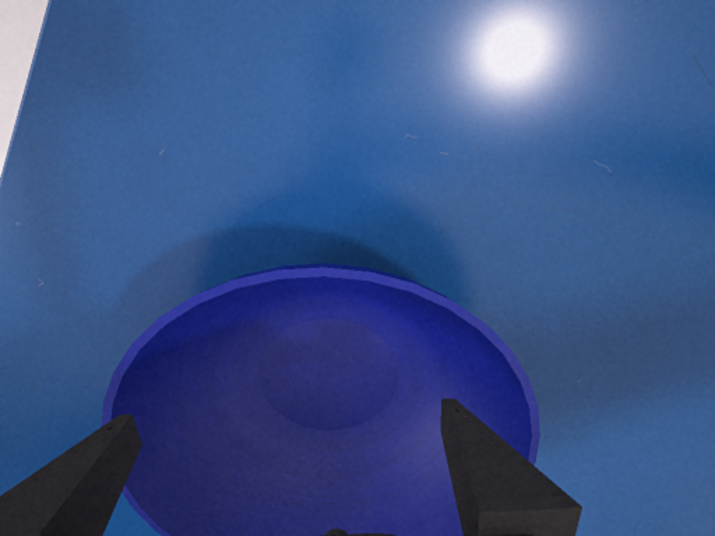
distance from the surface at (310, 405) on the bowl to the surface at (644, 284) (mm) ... 160
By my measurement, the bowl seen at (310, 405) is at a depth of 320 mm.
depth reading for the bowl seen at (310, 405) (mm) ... 320
